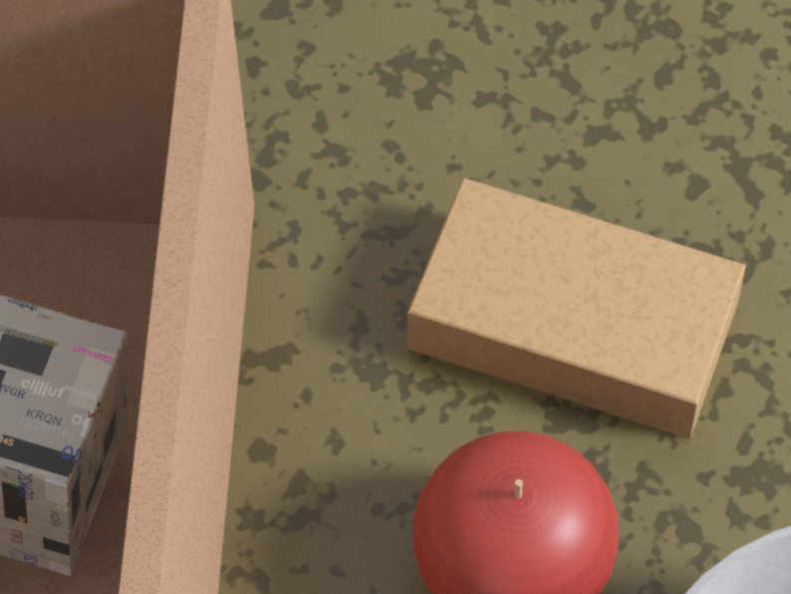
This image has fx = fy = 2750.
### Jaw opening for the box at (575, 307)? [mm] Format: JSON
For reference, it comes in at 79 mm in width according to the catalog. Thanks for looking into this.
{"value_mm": 79}

